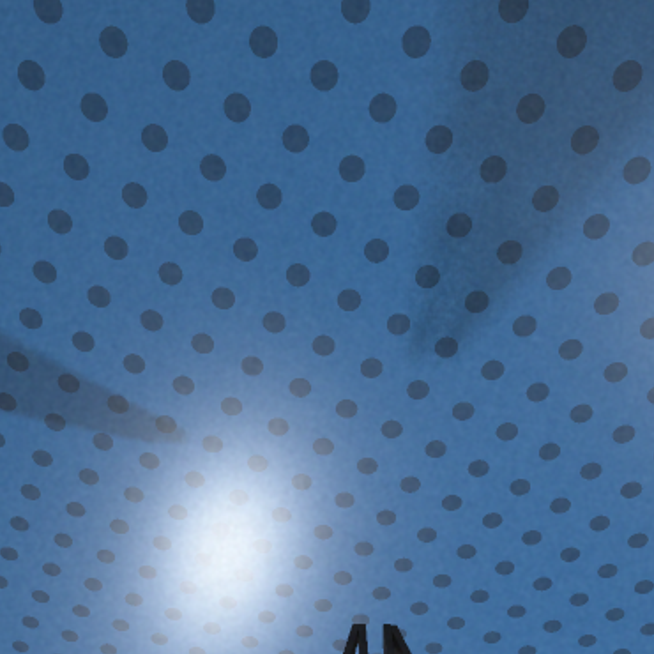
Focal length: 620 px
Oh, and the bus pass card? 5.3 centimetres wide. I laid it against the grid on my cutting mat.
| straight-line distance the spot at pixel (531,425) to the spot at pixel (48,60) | 13 centimetres. |
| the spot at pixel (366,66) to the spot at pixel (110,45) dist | 5 centimetres. |
